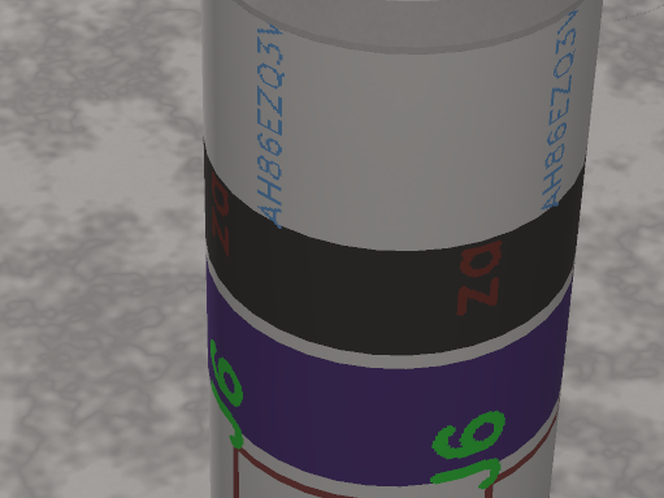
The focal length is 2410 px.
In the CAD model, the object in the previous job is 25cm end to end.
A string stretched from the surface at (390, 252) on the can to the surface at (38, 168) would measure 18.8cm.
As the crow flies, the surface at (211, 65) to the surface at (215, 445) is 7cm.
